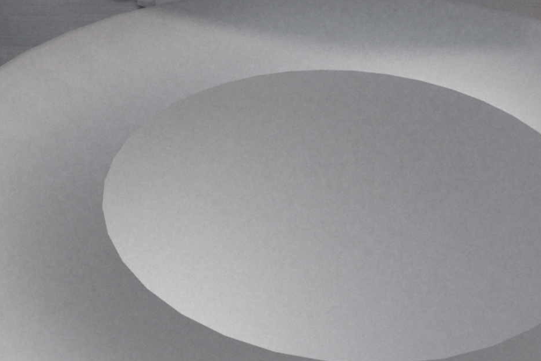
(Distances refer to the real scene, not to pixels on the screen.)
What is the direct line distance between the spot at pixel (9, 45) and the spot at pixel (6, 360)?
187 millimetres

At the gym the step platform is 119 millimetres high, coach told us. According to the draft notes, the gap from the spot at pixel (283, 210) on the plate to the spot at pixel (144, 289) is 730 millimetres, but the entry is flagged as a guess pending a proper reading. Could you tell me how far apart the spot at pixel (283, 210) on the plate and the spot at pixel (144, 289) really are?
47 millimetres

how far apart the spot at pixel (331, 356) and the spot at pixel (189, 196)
69 millimetres

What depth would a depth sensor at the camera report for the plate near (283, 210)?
208 millimetres

